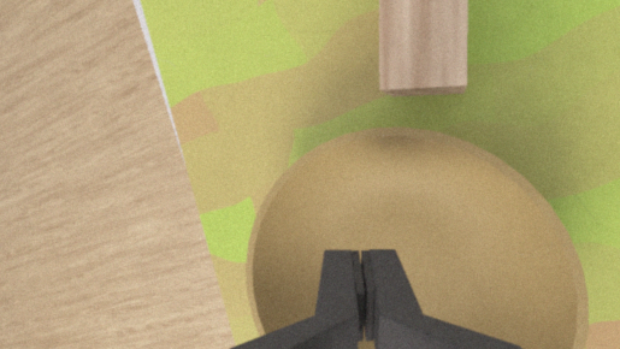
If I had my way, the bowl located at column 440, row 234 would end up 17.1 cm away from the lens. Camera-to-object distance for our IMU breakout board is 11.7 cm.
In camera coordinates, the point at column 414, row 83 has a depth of 11.6 cm.
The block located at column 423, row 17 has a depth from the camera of 11.3 cm.
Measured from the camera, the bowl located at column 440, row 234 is 14.3 cm away.
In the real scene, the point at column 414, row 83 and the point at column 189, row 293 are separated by 109.4 cm, point to point.
